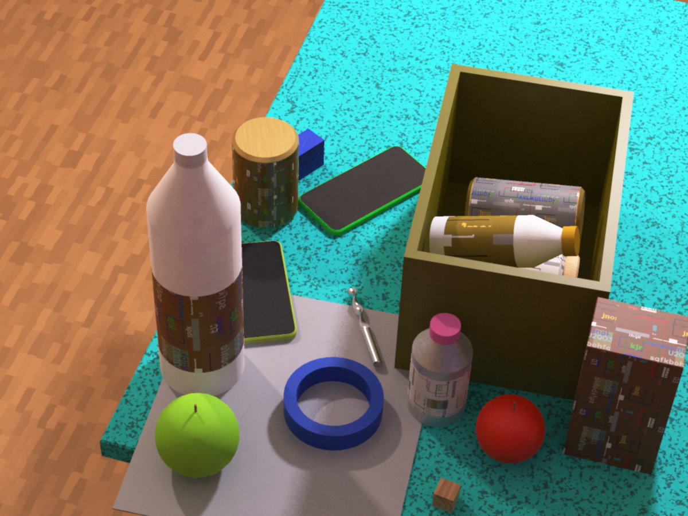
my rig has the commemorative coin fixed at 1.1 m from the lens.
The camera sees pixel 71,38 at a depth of 3.24 m.
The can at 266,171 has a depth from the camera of 1.68 m.
